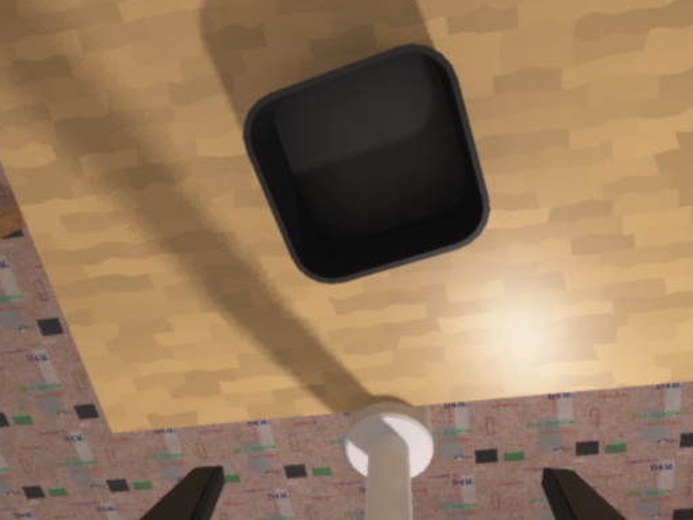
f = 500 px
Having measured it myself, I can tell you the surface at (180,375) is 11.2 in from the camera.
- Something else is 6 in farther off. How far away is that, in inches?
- 17.2 in
